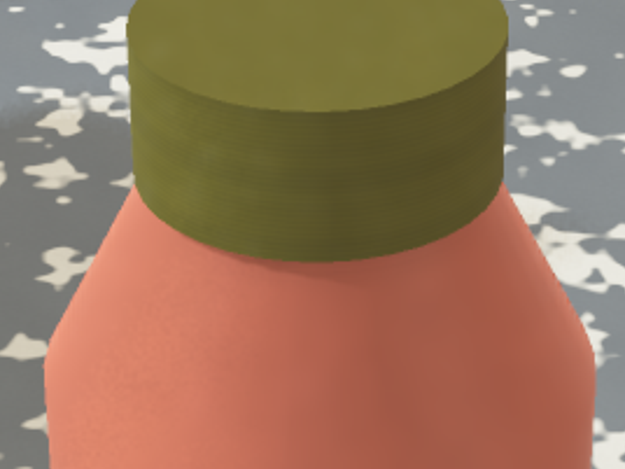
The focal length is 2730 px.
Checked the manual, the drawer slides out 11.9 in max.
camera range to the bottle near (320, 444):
8.3 in.
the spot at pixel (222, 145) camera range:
8.1 in.
